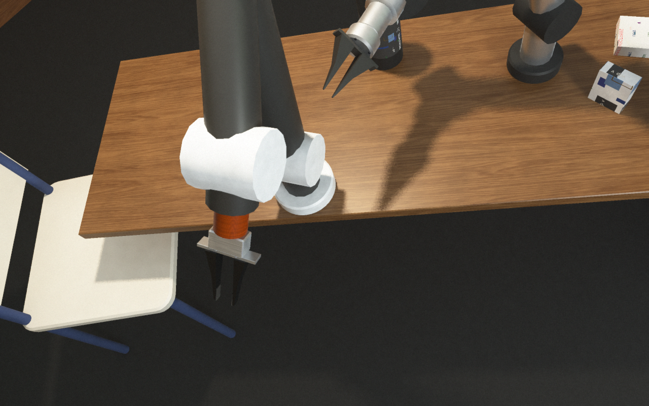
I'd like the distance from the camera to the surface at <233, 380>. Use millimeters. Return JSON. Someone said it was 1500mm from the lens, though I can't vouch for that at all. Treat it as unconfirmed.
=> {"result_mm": 1566}
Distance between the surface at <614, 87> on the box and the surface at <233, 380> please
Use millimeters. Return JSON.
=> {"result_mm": 1303}
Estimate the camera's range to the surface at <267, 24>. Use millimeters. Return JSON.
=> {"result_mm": 704}
